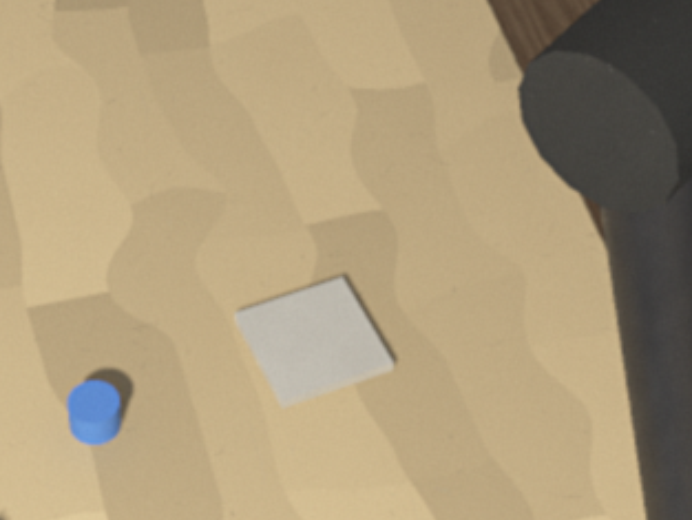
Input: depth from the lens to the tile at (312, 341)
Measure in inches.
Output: 50.8
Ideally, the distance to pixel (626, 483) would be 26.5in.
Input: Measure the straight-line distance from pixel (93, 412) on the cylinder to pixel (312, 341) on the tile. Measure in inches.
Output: 5.5
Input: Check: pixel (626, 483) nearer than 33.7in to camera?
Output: No.
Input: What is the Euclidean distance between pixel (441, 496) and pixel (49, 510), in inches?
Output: 8.6
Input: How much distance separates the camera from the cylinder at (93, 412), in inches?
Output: 48.6
